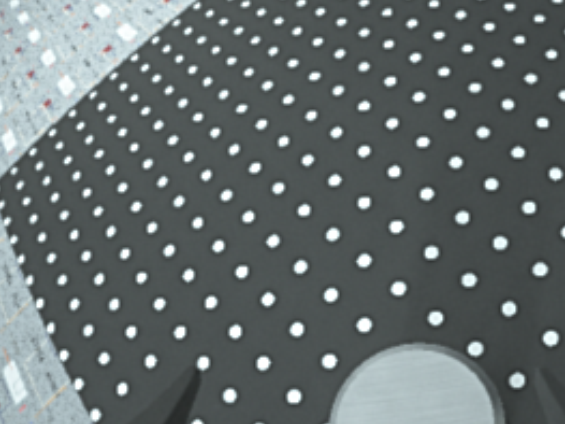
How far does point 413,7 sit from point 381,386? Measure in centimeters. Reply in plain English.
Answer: The vector from point 381,386 to point 413,7 has a length of 39.1 centimetres.
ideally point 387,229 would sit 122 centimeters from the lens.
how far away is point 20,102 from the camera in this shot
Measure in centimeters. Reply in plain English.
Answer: In camera coordinates, point 20,102 has a depth of 226.2 centimetres.
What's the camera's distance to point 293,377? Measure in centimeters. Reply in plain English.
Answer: The distance between the lens and point 293,377 is 35.3 centimetres.
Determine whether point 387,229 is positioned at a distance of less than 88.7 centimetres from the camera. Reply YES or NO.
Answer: YES
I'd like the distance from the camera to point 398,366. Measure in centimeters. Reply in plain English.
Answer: In camera coordinates, point 398,366 has a depth of 22.1 centimetres.
